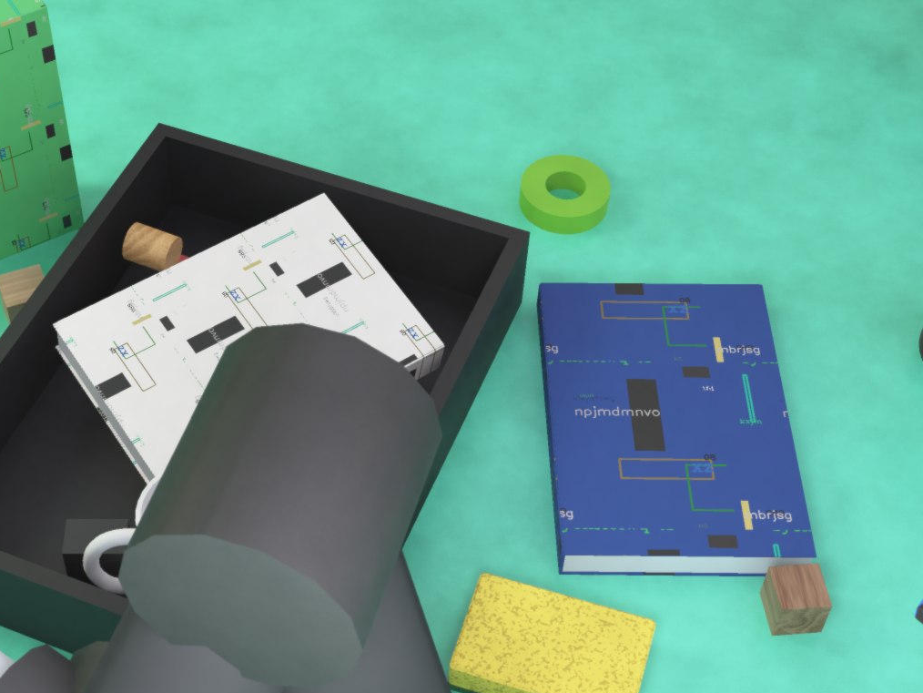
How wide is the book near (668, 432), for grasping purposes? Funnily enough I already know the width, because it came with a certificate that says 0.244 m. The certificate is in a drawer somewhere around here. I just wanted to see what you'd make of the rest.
0.244 m.
